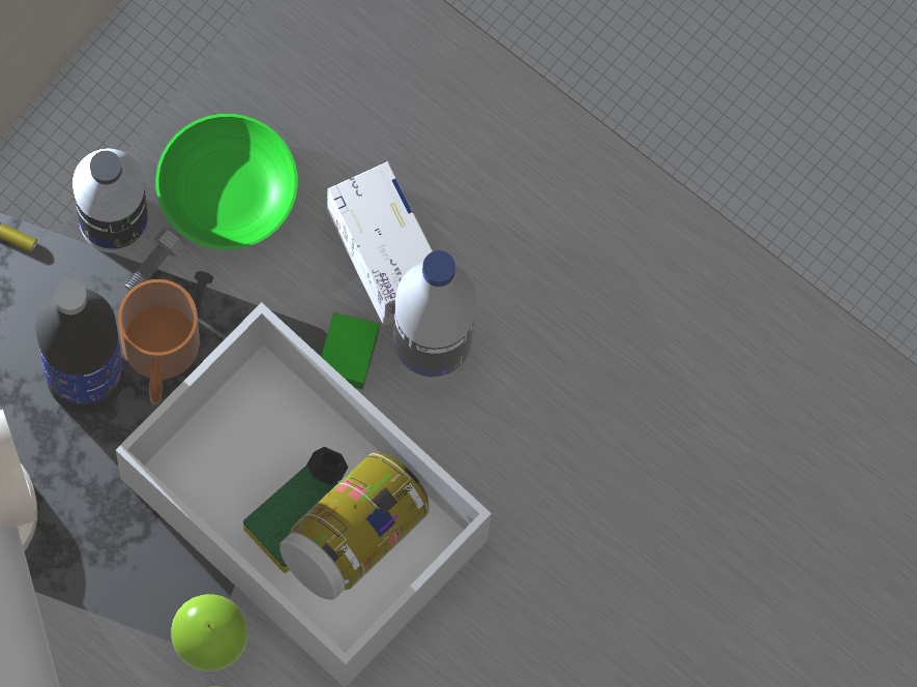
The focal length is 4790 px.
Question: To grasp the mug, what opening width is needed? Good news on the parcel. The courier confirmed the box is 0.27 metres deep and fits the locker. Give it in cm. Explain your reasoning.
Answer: Distance: about 458.9 cm
Edges: (122, 346), (198, 335)
Apparent size = sqrt((198 - 122)^2 + (346 - 335)^2) = 77 px
Actual size = distance * apparent size / focal length = 458.9 * 77 / 4790 = 7.4 cm
